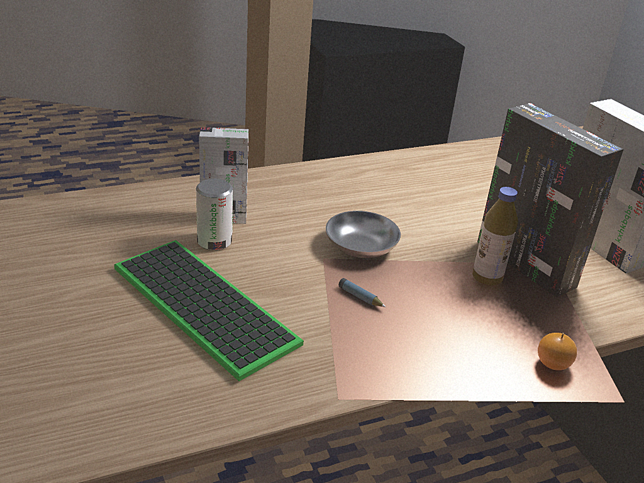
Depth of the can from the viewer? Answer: approx. 4.4 ft
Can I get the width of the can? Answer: approx. 0.2 ft
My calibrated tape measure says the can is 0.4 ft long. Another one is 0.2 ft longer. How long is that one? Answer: 0.6 ft
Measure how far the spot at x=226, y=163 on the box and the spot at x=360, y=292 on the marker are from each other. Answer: approx. 1.1 ft
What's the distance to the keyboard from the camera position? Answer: approx. 3.7 ft
